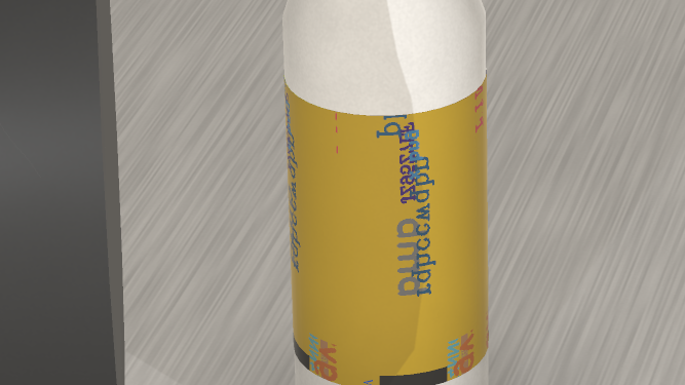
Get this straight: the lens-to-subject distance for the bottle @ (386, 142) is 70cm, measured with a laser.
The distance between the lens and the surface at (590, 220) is 82cm.
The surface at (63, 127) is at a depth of 56cm.
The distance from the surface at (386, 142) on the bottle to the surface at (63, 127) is 15cm.
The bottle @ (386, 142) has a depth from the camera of 70cm.
